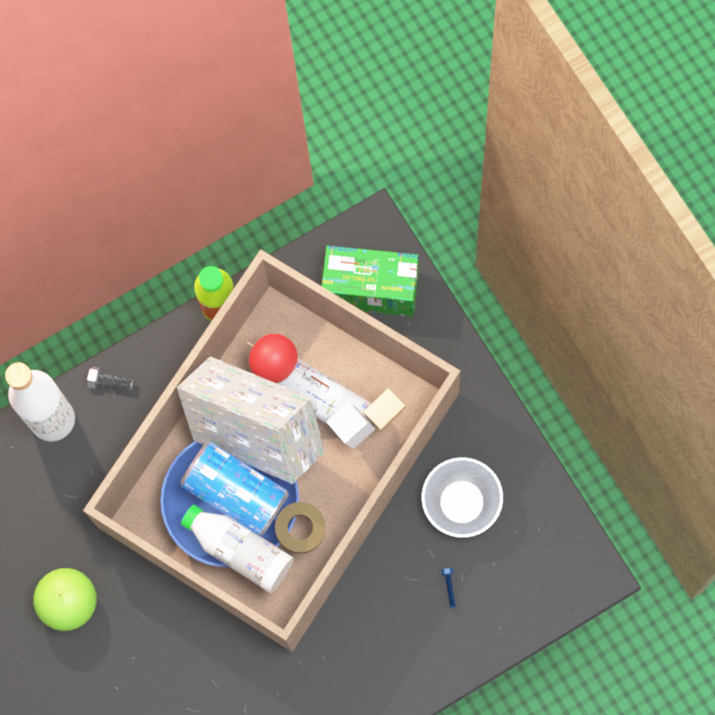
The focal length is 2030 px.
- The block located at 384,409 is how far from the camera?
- 2.57 meters
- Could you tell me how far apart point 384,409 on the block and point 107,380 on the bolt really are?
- 0.37 meters
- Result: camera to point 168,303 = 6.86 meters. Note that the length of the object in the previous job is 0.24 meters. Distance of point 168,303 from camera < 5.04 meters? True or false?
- False
